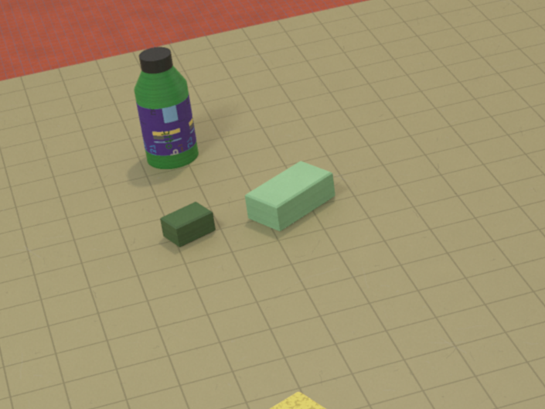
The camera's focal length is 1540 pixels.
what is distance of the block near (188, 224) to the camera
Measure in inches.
52.5
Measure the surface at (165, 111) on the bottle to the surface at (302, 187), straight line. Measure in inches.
6.5
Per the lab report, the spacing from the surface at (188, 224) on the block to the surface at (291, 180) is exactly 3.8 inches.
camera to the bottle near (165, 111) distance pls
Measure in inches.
53.6
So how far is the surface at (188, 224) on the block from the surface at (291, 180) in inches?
3.8
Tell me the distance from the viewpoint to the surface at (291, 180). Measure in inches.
51.1
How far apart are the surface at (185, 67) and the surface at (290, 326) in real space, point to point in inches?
19
